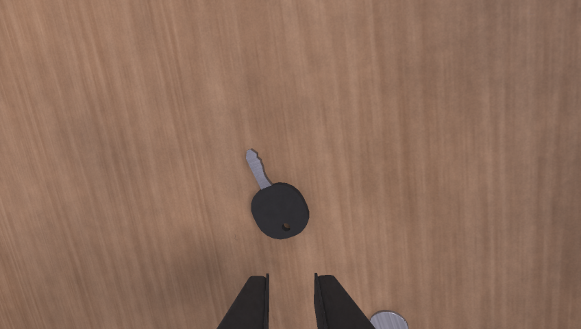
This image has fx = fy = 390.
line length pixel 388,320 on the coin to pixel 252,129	10.7 cm
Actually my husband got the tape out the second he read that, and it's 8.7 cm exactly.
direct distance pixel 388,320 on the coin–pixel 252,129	8.7 cm
